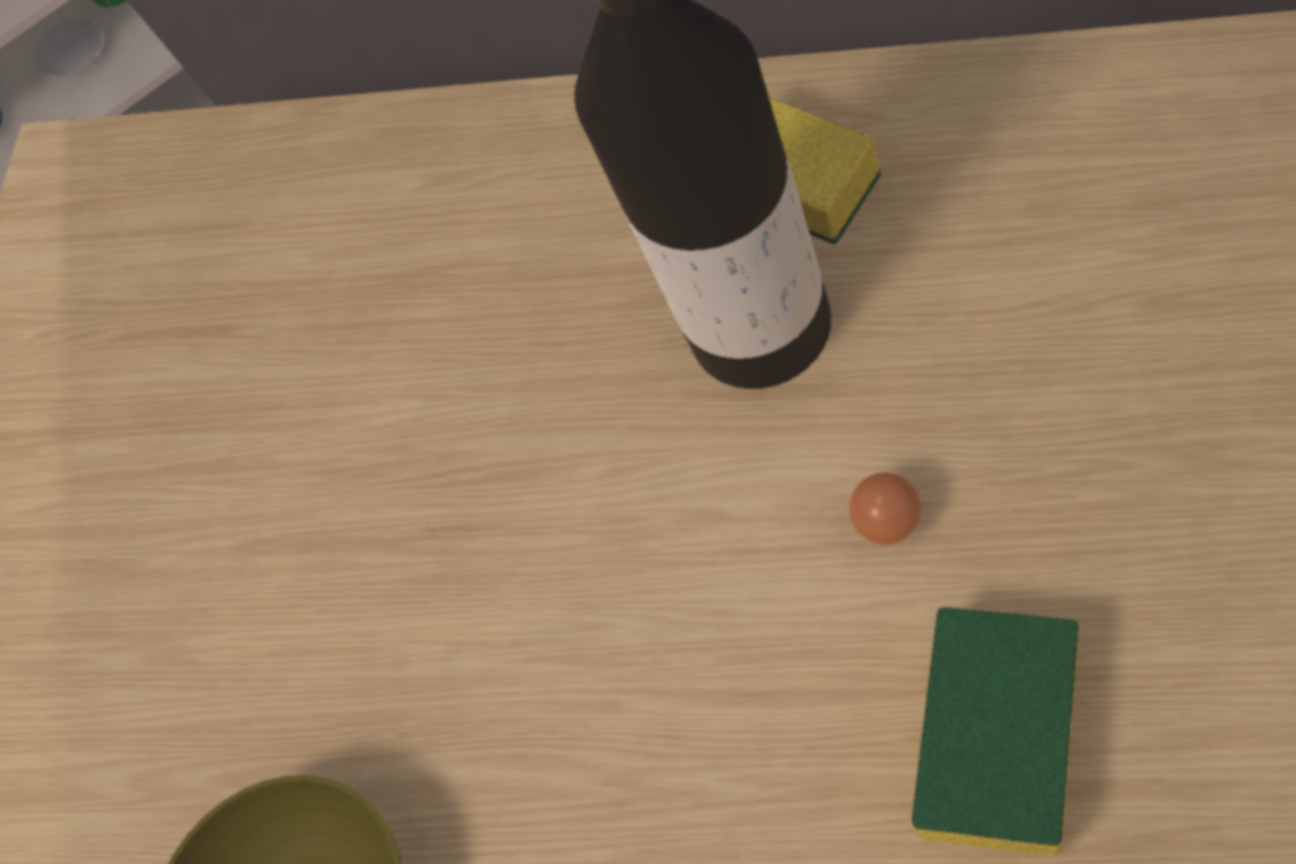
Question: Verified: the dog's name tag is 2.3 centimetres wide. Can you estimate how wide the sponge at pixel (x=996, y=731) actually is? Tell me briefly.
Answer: 7.1 centimetres wide.

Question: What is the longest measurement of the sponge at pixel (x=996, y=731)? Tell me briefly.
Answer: 11.5 centimetres.

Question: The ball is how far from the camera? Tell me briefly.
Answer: The camera is 77.8 centimetres from the ball.

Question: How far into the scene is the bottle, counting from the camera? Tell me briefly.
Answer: 67.3 centimetres.

